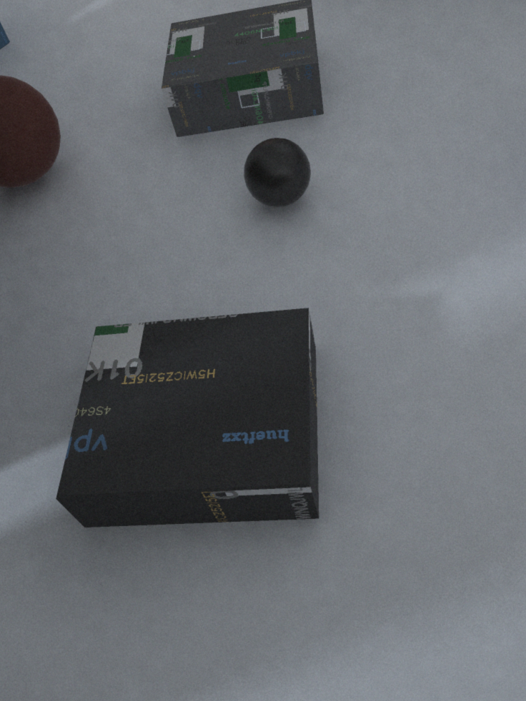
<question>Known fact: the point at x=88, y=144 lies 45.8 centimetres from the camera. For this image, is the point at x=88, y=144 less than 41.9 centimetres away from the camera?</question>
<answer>no</answer>
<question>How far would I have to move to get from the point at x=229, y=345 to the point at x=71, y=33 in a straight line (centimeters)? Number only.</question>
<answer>40.7</answer>
